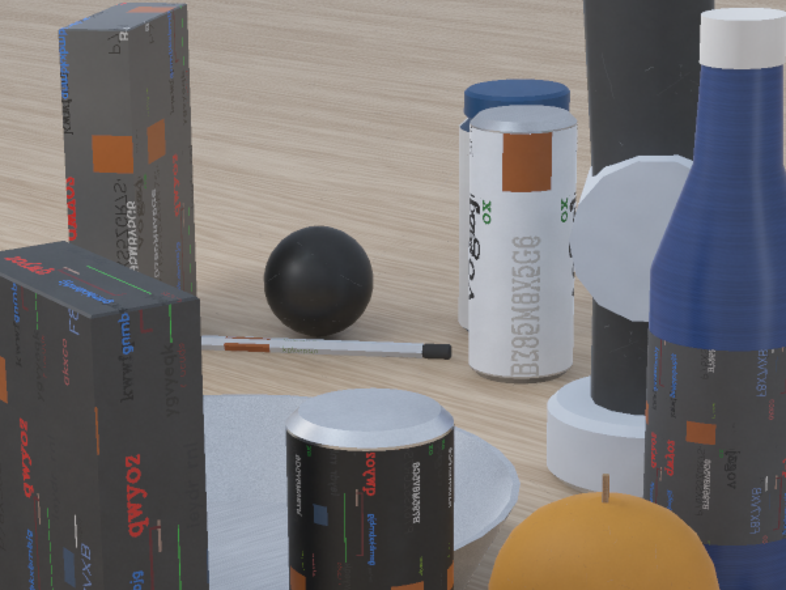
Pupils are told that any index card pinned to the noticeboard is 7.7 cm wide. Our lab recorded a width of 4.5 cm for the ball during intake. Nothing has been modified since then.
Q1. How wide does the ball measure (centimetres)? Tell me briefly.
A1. According to the information above, 4.5 cm.

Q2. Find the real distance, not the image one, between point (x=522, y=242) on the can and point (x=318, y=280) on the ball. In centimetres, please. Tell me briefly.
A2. 10.1 cm

